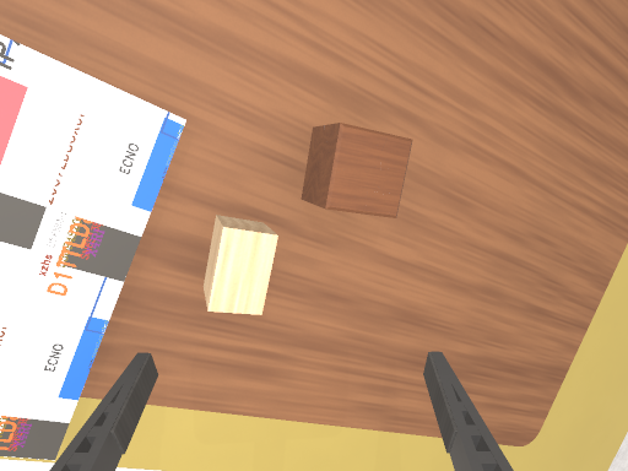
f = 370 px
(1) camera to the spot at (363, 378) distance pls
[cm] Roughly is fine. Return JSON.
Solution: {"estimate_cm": 20}
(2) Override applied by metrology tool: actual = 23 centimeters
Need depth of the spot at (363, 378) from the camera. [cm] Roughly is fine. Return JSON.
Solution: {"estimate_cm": 23}
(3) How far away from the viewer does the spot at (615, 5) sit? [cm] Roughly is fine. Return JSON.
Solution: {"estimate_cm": 23}
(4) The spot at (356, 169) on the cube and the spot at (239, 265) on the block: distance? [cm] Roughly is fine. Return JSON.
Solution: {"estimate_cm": 6}
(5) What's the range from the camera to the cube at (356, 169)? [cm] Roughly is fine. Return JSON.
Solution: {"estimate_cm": 16}
